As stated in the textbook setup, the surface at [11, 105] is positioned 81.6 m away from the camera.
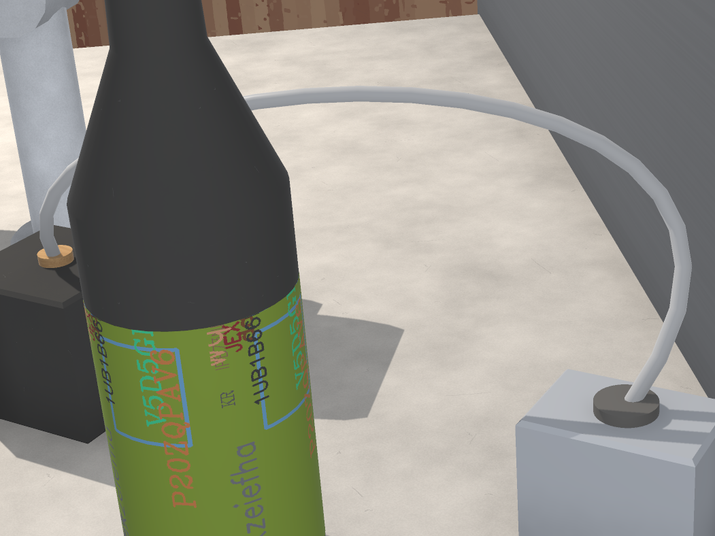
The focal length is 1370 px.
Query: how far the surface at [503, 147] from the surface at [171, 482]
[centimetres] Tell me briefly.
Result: Estimated: 61.1 cm.
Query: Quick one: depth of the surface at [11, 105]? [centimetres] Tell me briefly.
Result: About 81.6 cm, going by the photo. Is 81.6 m a typo?
